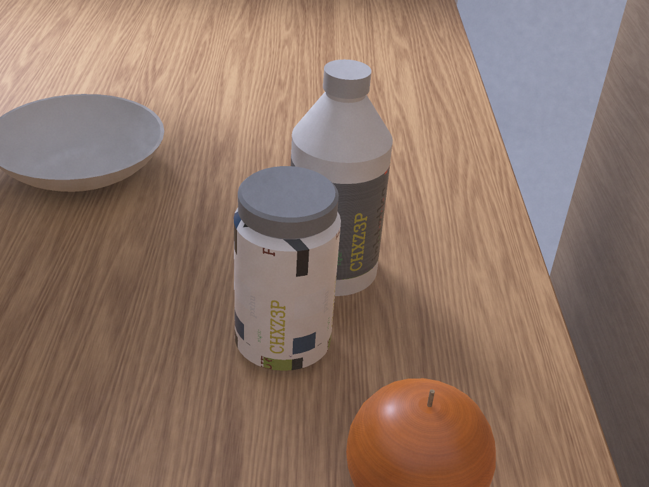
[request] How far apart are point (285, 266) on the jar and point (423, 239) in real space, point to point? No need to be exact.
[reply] approx. 21 cm
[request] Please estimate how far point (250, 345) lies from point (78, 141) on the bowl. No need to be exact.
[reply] approx. 32 cm
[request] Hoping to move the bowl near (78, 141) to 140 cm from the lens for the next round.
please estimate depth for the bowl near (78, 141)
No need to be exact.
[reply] approx. 73 cm
